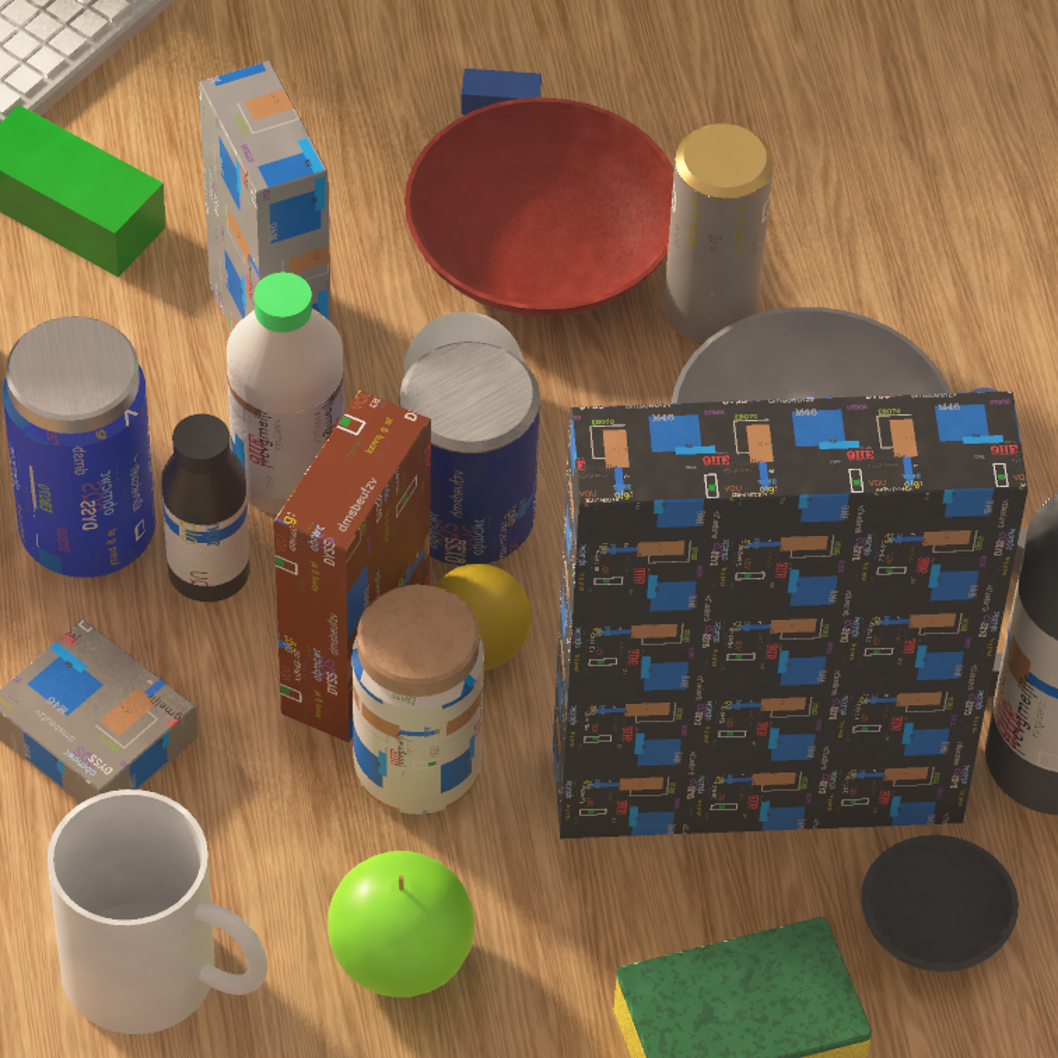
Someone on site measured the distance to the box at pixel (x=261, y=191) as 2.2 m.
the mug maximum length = 0.12 m
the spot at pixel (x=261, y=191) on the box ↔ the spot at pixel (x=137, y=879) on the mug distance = 0.35 m
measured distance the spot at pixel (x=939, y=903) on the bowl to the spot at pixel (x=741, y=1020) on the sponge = 0.14 m
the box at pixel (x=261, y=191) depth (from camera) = 2.2 m
